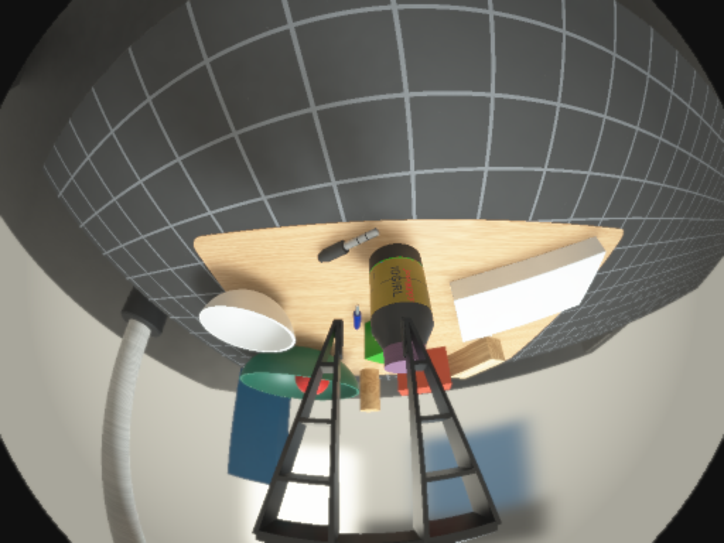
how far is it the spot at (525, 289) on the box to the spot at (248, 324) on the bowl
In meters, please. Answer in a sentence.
It comes to 0.32 m.

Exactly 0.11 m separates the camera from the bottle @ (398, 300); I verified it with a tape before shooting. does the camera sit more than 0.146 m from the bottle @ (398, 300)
no

